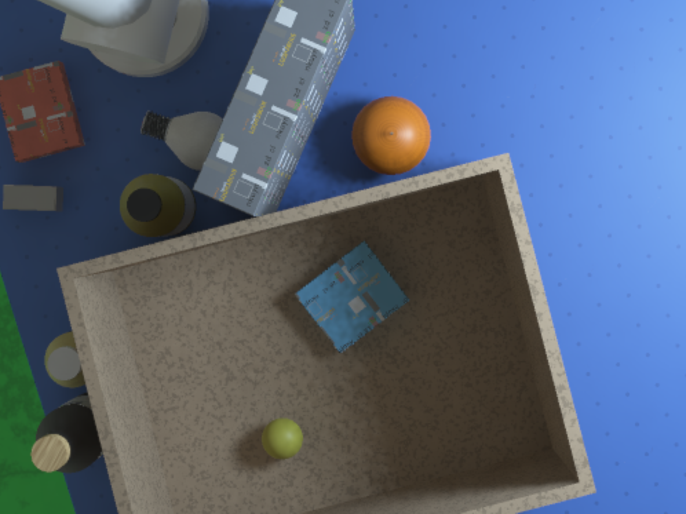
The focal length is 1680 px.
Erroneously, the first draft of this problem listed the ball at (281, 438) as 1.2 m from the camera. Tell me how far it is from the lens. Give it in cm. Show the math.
True span ~ 3.8 cm
Edges: (268, 453), (296, 424)
Apparent span = sqrt((296 - 268)**2 + (453 - 424)**2) = 40 px
Distance = focal length * true span / apparent span = 1680 * 3.8 / 40 = 159.6 cm
